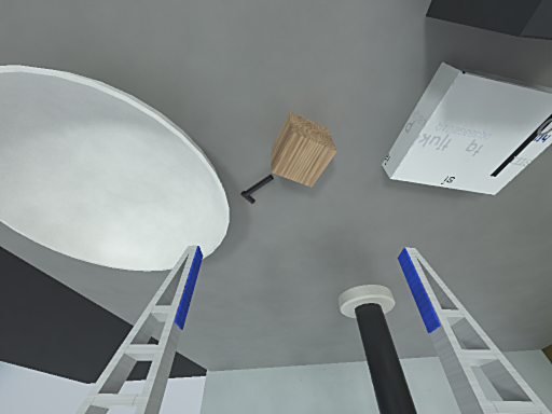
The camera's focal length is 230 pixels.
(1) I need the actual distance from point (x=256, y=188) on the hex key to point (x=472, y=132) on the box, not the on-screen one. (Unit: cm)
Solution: 17.9 cm.
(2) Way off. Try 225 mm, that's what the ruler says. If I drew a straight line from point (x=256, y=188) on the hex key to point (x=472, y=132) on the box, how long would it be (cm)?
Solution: 22.5 cm.
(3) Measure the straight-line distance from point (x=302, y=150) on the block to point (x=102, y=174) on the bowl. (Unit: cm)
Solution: 23.6 cm.
